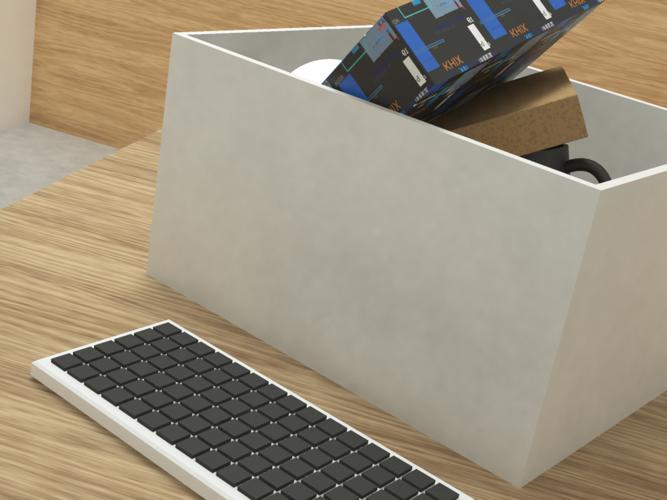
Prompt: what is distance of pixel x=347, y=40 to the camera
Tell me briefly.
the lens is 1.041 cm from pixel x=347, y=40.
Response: Roughly 1.041 m. The 1.041 cm figure must have the wrong number or unit.

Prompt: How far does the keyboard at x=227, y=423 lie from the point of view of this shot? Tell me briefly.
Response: It's roughly 0.716 m from the lens.

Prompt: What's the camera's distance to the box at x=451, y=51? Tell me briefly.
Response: Estimated at 0.741 m.

